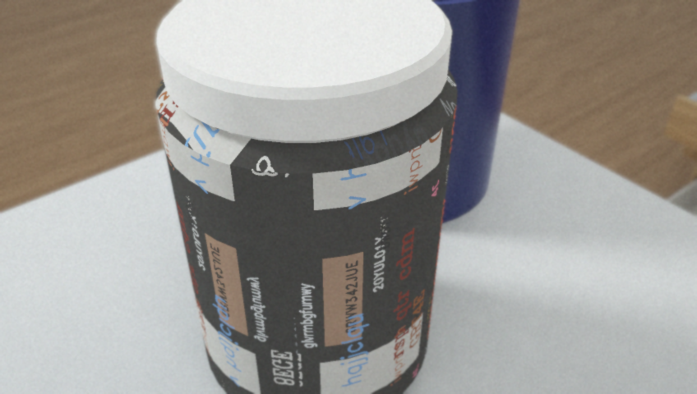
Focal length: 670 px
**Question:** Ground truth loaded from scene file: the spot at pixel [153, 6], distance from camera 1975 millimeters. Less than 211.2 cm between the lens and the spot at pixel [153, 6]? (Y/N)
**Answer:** Y

